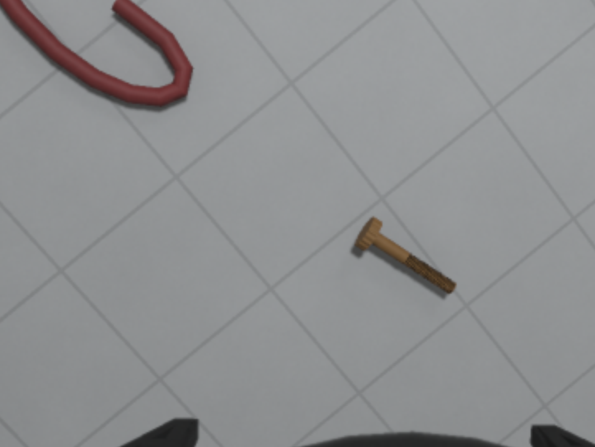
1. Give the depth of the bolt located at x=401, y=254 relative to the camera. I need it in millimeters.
244
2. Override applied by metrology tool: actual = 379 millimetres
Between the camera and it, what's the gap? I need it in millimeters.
379
